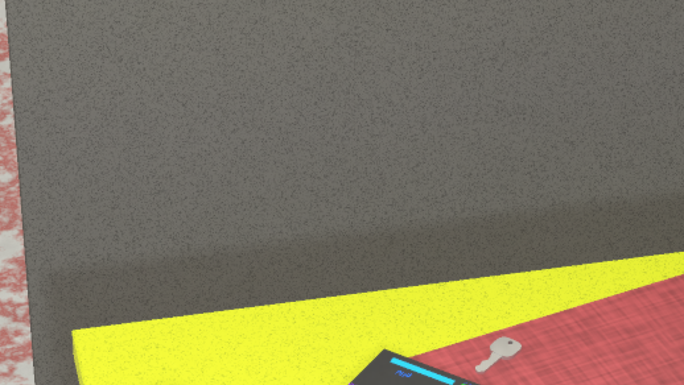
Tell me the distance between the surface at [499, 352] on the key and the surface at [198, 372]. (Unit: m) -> 0.22 m
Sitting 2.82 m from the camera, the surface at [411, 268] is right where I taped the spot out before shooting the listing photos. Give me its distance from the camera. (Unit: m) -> 2.82 m
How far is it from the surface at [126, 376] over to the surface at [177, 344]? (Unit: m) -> 0.05 m
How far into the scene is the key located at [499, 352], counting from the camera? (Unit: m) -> 2.41 m
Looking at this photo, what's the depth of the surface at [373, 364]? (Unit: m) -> 2.38 m
